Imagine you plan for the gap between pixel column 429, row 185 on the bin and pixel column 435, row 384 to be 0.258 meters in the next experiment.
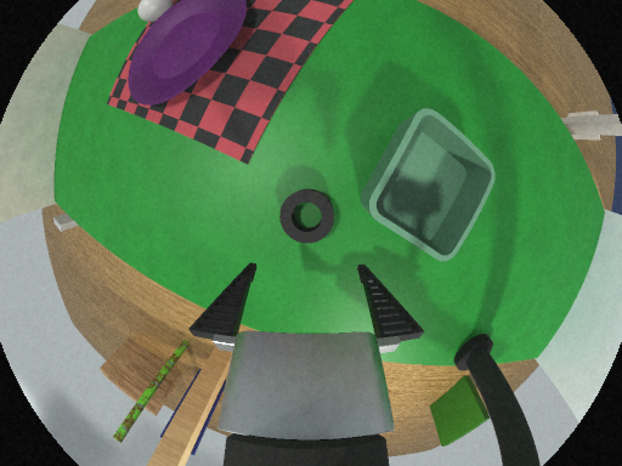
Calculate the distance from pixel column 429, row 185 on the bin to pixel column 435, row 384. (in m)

2.023 meters

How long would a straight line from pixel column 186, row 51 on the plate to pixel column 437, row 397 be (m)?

2.712 meters

